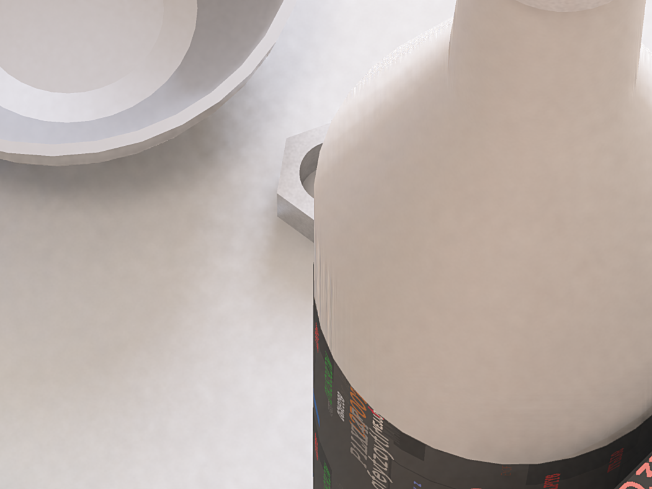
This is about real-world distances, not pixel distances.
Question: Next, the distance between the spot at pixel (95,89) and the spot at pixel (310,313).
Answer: 8 centimetres

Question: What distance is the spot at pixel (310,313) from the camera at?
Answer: 78 centimetres

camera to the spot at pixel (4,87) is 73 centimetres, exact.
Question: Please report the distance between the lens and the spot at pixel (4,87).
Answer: 73 centimetres

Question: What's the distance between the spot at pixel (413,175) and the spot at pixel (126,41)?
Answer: 24 centimetres

